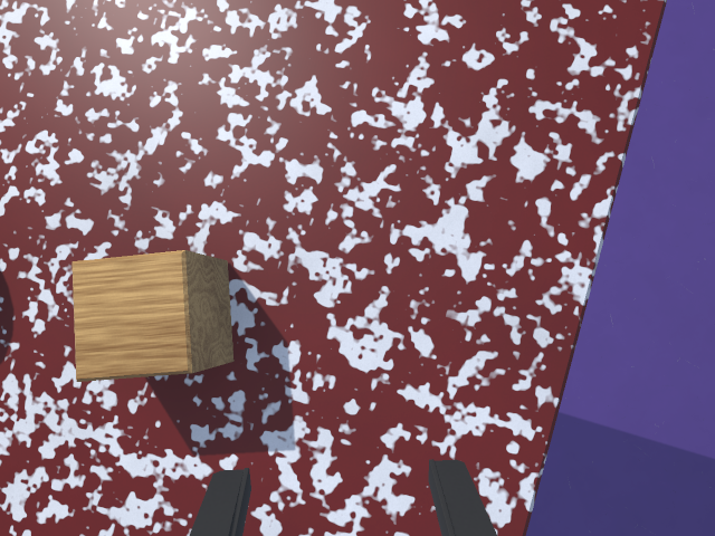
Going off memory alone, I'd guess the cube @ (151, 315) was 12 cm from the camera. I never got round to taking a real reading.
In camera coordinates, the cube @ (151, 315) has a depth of 20 cm.
